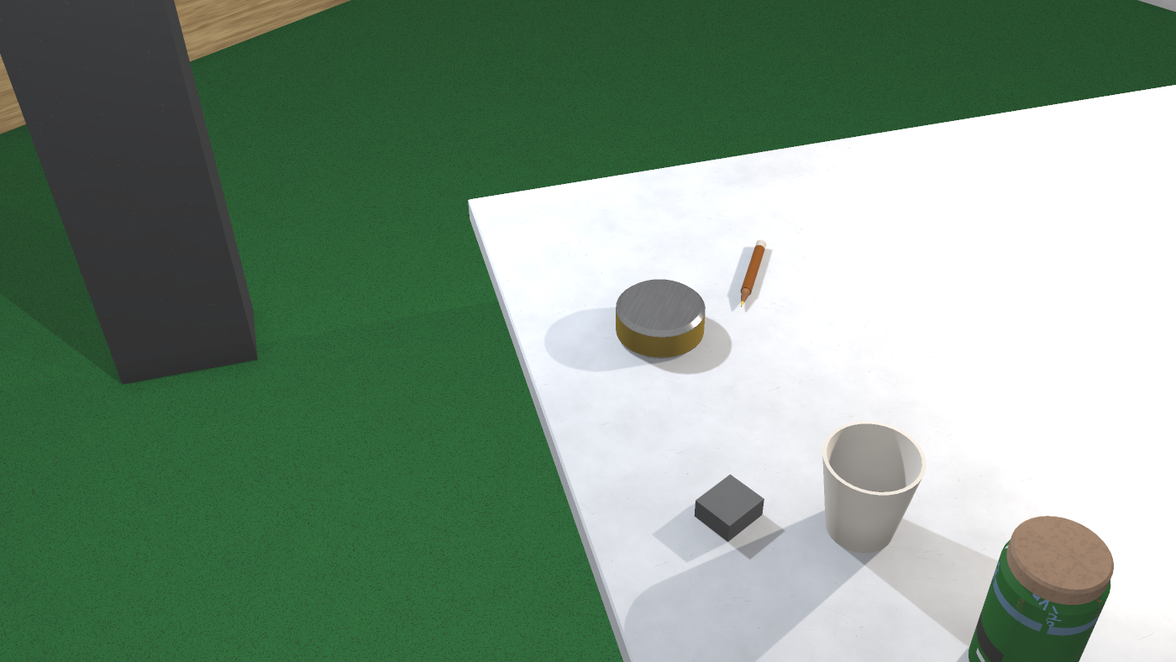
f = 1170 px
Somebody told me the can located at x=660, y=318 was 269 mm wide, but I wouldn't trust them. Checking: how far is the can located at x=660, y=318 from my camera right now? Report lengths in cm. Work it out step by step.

True span ≈ 8.2 cm
Opposite edges: (616, 318), (704, 318)
Span in the image = 704 - 616 = 88 px
Depth = focal length × true span / span in the image = 1170 × 8.2 / 88 = 109.0 cm
